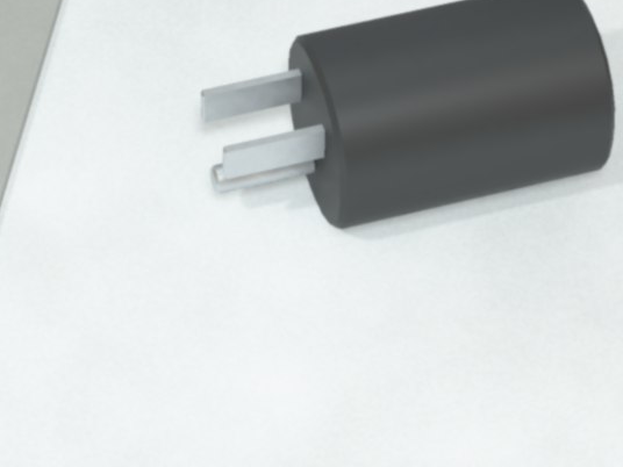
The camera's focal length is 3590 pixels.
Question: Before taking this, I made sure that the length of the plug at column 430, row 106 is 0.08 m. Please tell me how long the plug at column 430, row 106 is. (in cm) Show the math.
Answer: True size ≈ 8.0 cm, as given
There's nothing to calculate: the length is 8.0 cm.
